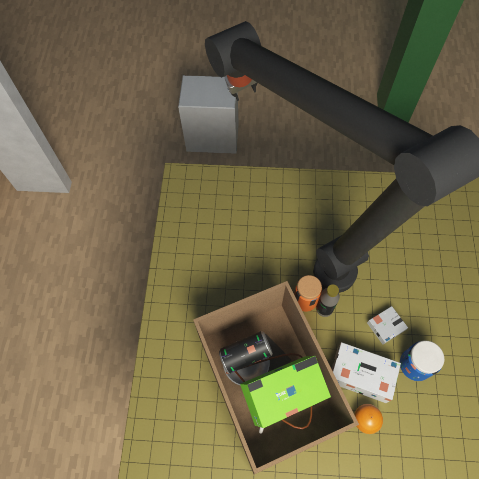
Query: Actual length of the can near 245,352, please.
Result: 0.4 feet
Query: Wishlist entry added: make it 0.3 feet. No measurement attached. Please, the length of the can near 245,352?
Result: 0.4 feet
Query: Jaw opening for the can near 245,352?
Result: 0.2 feet
